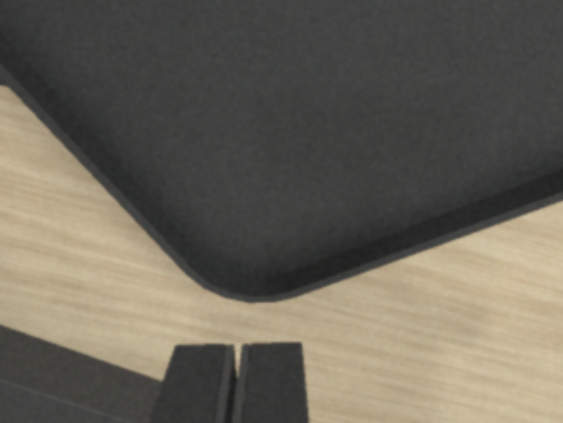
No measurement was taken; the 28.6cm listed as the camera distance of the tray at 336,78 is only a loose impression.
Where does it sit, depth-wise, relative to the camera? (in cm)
26.7

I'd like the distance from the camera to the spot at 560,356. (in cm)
36.8

